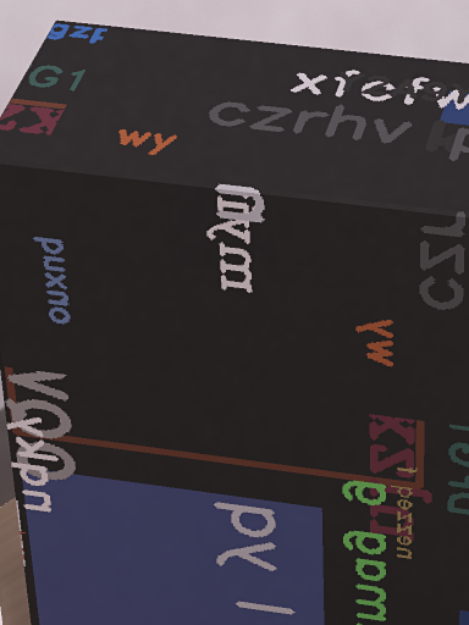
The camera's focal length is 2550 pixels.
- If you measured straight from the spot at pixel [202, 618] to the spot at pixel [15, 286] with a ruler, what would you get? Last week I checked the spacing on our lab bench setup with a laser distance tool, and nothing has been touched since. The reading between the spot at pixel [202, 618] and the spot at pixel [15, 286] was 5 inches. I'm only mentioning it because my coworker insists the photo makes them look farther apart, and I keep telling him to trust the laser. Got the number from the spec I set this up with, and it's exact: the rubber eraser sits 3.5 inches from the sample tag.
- 5 inches
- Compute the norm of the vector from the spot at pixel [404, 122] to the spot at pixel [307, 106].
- roughly 1.1 inches
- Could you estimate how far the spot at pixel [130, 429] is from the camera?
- roughly 28.6 inches
